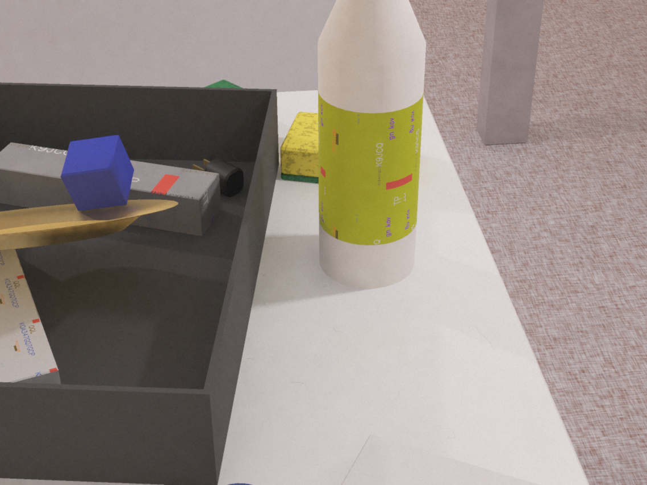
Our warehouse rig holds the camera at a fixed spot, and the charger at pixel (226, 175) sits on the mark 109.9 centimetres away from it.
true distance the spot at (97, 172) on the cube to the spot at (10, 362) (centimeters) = 20.5
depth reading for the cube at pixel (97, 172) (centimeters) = 96
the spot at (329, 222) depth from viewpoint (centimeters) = 97
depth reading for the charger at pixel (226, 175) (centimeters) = 109.9
